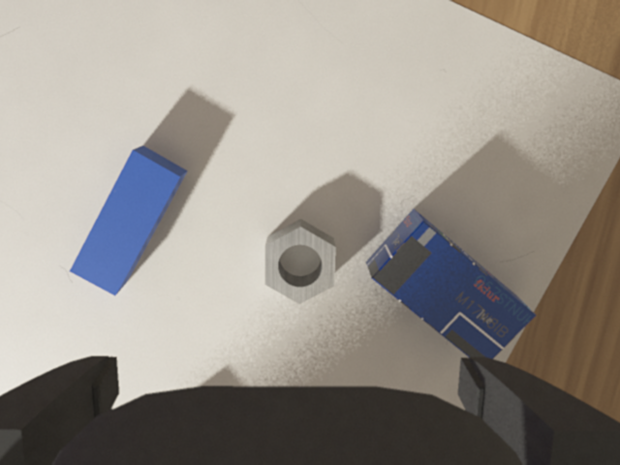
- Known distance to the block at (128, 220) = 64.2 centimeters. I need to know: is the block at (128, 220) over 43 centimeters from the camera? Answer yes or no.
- yes
